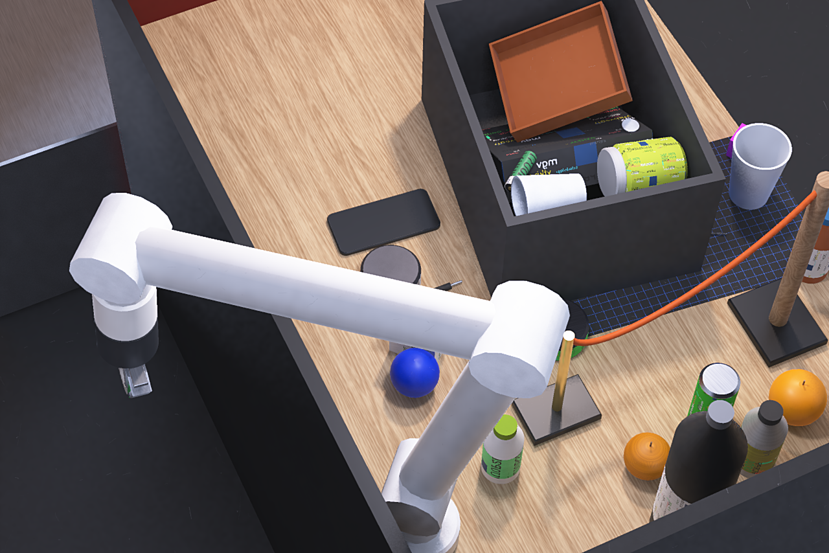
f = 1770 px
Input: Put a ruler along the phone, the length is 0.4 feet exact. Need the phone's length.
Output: 0.4 feet
